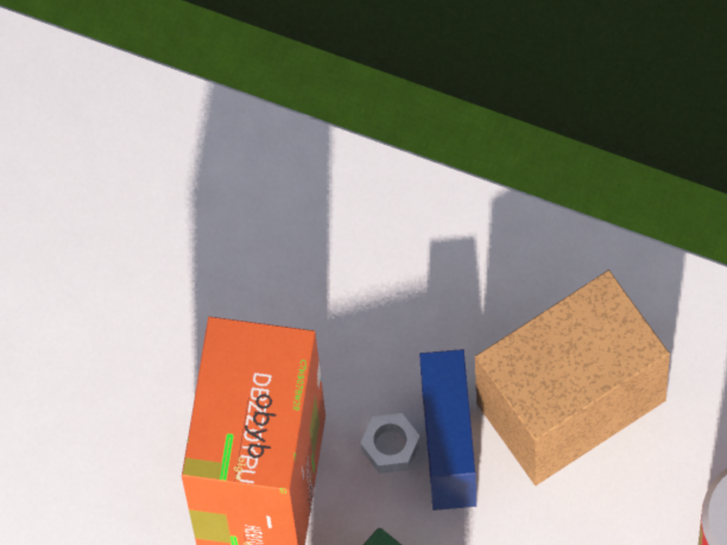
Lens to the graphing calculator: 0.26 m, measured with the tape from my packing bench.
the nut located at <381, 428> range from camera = 3.34 m.
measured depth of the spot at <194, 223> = 3.4 m.
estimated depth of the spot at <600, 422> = 3.3 m.
